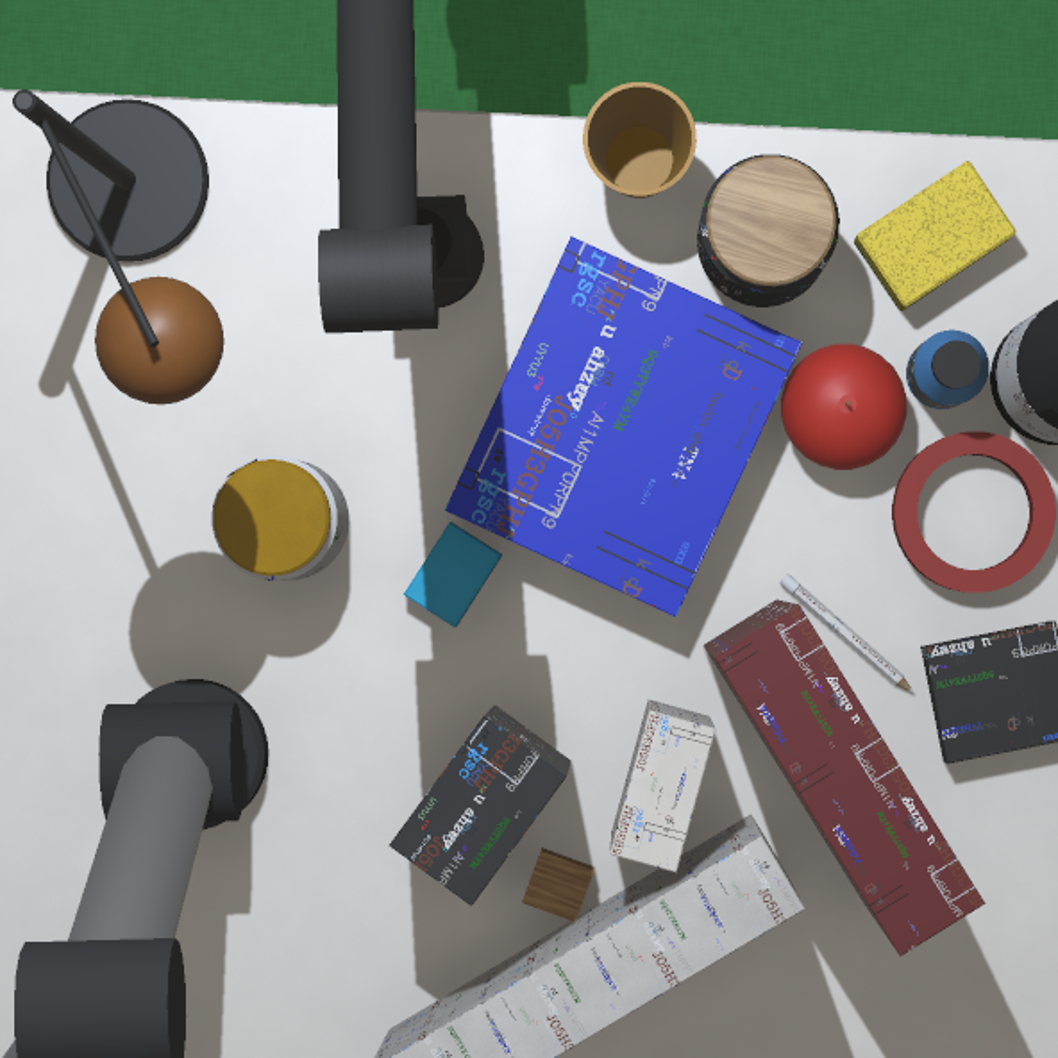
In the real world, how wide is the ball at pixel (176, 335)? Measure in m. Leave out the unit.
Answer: 0.07
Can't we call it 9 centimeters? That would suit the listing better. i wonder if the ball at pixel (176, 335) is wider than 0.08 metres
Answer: No.
